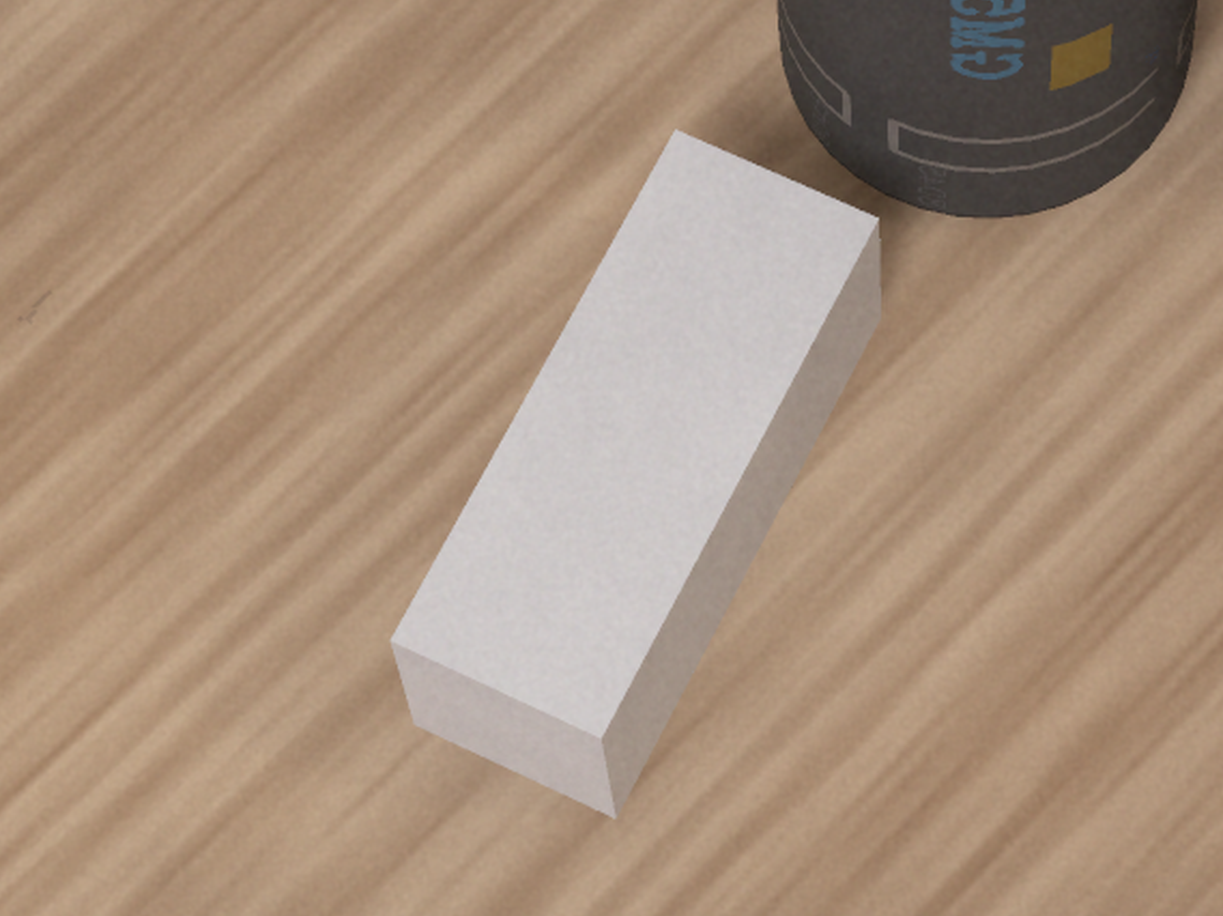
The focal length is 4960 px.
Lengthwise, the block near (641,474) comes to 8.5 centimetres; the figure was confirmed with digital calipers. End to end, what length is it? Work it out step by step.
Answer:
Physical span = 8.5 cm (your figure)
There's nothing to calculate: the length is 8.5 cm.
